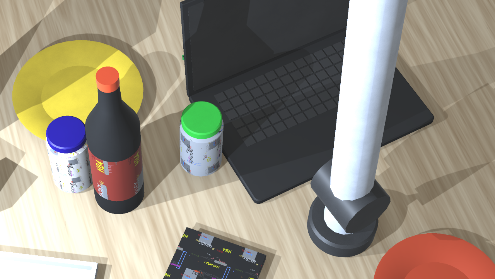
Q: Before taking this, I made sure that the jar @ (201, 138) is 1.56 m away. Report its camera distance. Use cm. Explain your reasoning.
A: Depth ≈ 156.0 cm (as stated)
So the depth is 156.0 cm.
